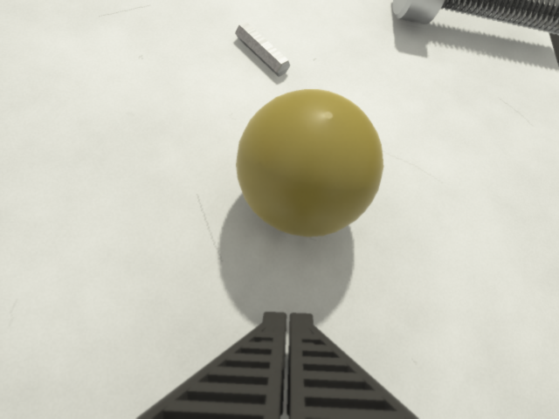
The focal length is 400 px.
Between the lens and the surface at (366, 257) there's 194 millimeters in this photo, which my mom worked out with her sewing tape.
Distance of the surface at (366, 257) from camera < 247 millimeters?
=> yes
